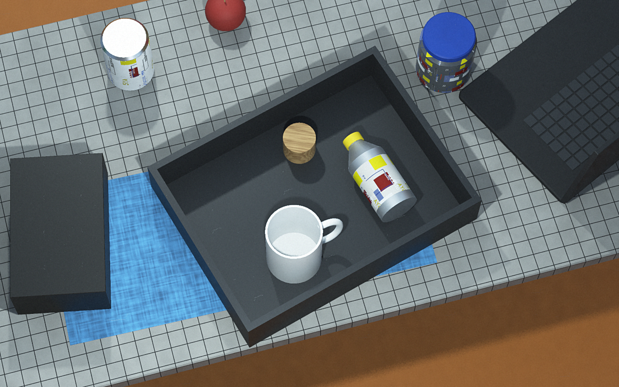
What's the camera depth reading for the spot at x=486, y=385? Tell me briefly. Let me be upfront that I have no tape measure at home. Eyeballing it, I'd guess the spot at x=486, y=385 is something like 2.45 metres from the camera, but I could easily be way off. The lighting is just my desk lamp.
Approximately 3.14 metres.
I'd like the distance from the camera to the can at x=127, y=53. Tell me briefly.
About 2.49 metres from the camera.
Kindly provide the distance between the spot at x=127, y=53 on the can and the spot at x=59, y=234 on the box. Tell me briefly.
Approximately 0.3 metres.
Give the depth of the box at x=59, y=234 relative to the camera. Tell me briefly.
About 2.41 metres from the camera.
